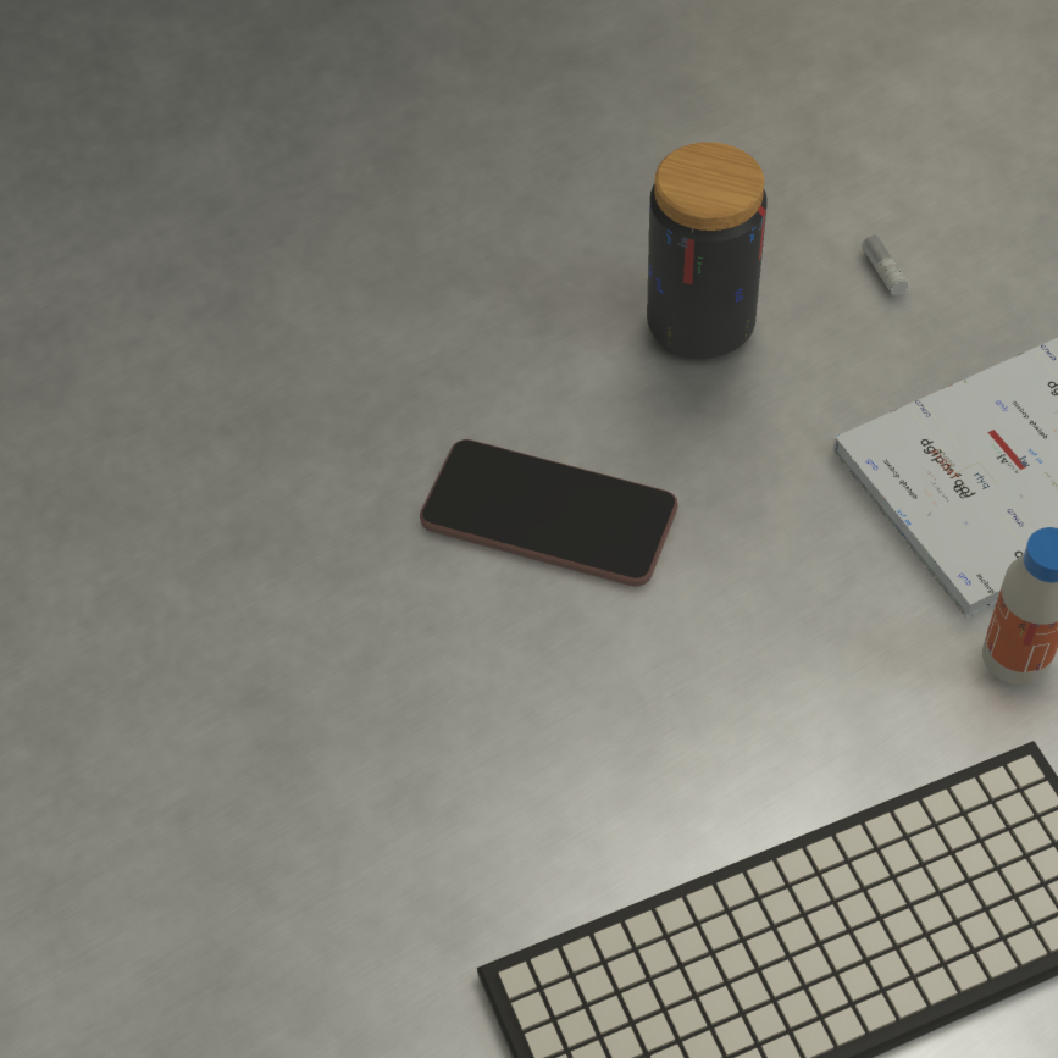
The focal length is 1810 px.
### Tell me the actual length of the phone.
159 mm

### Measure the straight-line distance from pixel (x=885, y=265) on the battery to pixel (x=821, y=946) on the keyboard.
531 mm

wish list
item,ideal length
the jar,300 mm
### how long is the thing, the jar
150 mm

